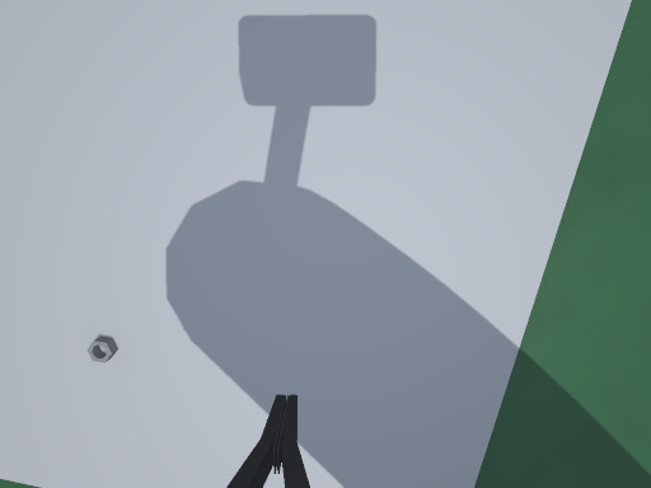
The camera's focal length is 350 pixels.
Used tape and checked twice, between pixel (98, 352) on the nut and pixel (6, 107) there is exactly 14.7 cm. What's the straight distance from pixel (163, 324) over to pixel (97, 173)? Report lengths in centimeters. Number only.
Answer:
9.4
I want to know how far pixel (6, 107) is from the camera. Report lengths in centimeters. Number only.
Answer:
19.2
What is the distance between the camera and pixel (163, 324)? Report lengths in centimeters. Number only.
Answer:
20.9
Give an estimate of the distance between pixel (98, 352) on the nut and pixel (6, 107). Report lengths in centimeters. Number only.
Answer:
14.7
